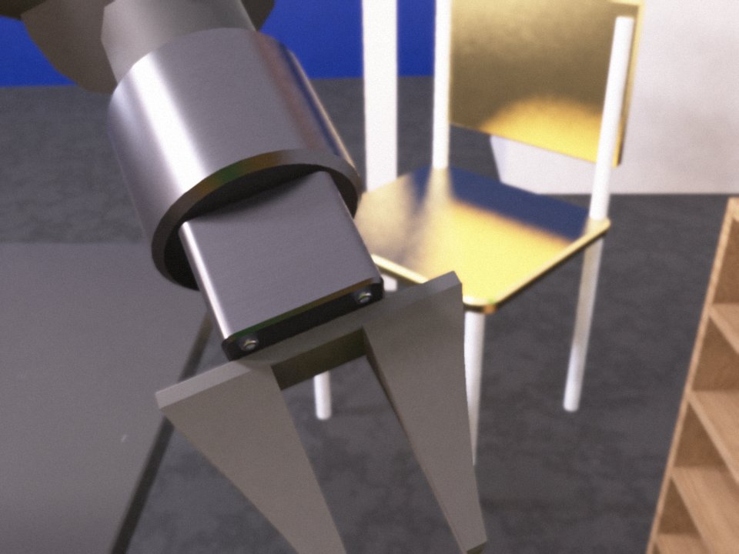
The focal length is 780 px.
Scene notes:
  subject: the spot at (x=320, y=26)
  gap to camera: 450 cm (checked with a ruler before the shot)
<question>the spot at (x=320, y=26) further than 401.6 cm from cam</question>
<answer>Yes.</answer>
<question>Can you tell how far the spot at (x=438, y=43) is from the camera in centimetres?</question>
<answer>Depth: 185.5 cm.</answer>
